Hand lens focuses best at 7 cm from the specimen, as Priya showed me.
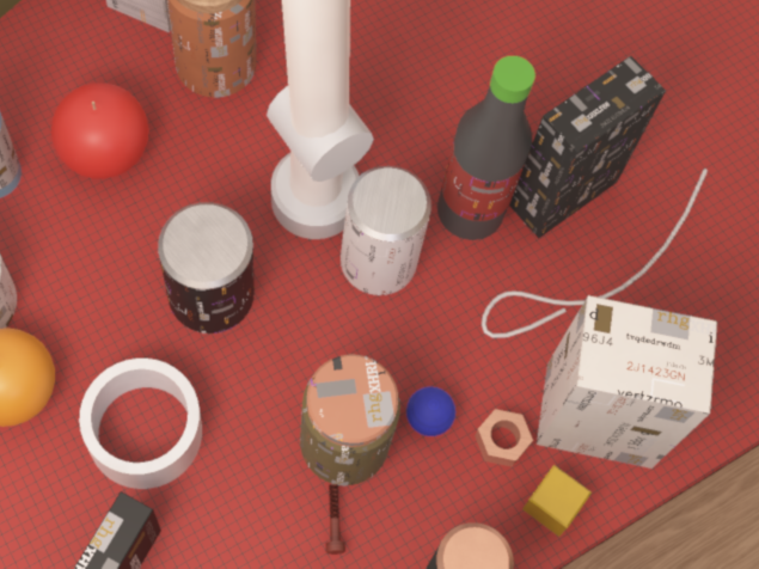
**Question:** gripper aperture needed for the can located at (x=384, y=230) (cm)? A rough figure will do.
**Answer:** approx. 6 cm

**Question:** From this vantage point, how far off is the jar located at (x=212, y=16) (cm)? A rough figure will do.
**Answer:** approx. 108 cm

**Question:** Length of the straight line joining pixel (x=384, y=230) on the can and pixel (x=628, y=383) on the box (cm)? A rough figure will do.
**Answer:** approx. 22 cm

